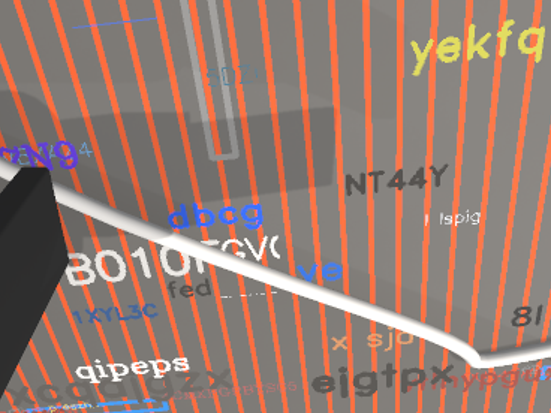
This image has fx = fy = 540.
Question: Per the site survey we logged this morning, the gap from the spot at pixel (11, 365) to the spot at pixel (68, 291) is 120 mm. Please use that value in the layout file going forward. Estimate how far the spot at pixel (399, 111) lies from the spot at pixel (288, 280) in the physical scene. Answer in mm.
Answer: 82 mm

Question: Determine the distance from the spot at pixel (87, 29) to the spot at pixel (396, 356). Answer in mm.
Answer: 193 mm

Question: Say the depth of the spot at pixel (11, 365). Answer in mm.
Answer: 117 mm

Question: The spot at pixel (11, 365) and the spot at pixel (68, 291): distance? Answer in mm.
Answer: 120 mm

